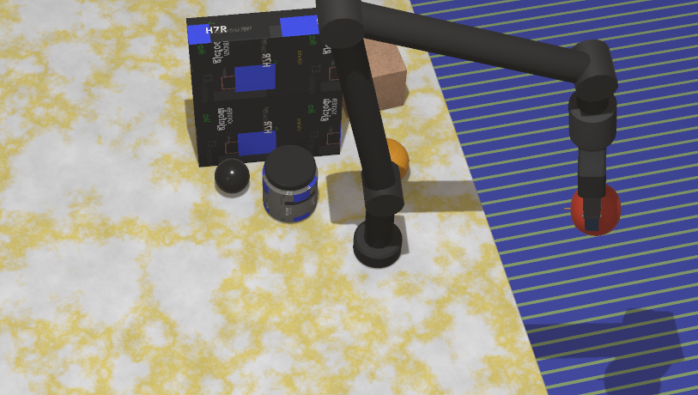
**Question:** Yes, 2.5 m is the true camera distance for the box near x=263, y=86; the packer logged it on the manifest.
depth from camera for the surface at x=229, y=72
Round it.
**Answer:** 2.5 m

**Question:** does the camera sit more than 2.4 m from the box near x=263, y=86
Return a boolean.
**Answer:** true

